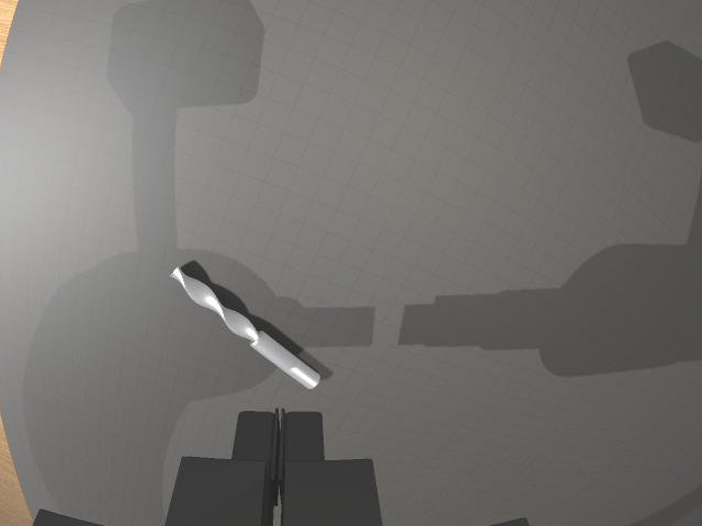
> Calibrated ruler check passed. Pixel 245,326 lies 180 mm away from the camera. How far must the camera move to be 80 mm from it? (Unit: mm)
100 mm
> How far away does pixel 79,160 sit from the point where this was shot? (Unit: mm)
143 mm
